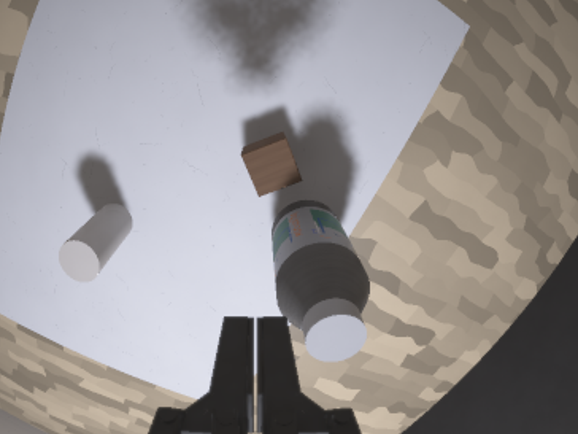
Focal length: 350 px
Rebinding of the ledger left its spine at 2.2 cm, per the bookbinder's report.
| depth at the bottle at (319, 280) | 17 cm. |
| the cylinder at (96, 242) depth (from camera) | 19 cm. |
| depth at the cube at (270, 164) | 22 cm. |
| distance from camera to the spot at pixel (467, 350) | 34 cm. |
